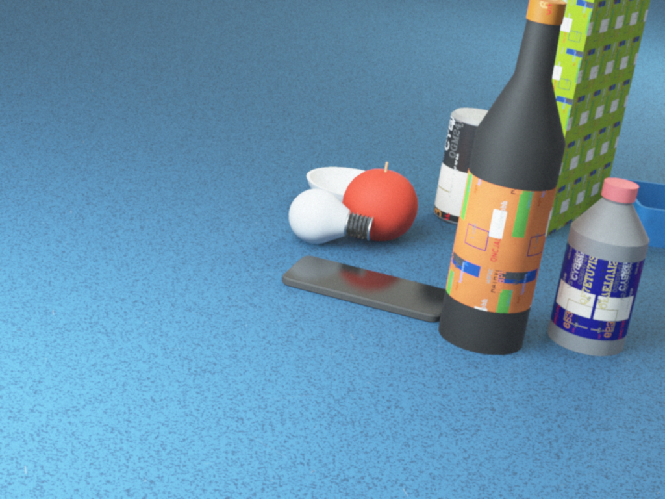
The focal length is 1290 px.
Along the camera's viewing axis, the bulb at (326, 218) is 128 cm out.
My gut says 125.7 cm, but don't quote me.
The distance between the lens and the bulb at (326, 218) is 128 cm.
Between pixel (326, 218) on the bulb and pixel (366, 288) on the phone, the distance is 11.6 cm.
